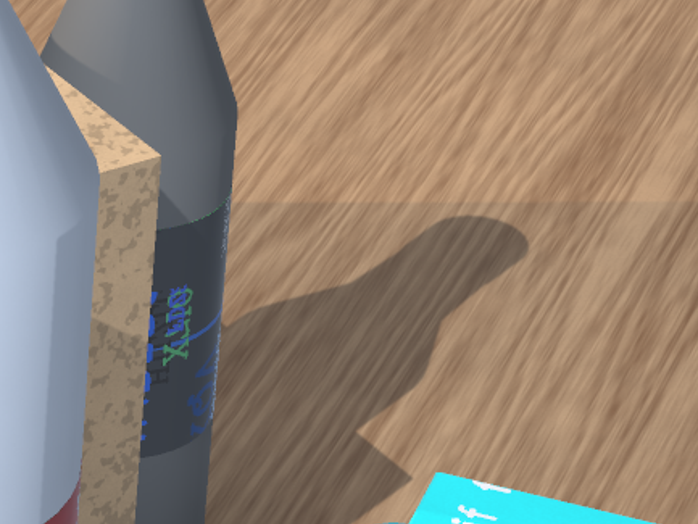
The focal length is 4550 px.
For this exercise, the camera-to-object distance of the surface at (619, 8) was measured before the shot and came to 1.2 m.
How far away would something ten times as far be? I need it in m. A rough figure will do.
12 m.
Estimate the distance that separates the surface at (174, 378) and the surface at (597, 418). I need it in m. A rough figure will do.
Roughly 0.13 m.
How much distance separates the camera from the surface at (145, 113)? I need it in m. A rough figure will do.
Roughly 0.9 m.
